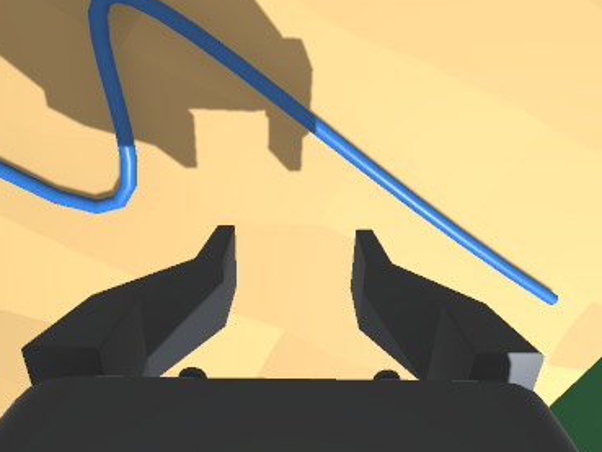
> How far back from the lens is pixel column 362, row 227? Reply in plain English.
The range from the camera to pixel column 362, row 227 is 19.6 centimetres.
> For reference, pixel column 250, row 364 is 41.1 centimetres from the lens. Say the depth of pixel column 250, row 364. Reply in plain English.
The depth of pixel column 250, row 364 is 41.1 centimetres.
